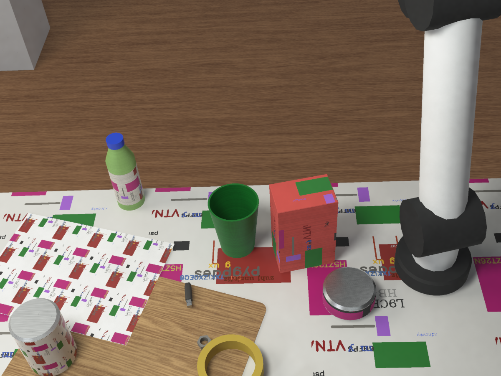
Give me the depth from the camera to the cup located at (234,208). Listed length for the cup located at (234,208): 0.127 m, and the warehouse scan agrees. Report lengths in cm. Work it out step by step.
True span = 12.7 cm, as given
Opposite edges: (227, 184), (249, 253)
Span in pixels = sqrt((249 - 227)**2 + (253 - 184)**2) = 72 px
Focal length ~ 660 px
Distance = focal length * true span / span in pixels = 660 * 12.7 / 72 = 116.4 cm
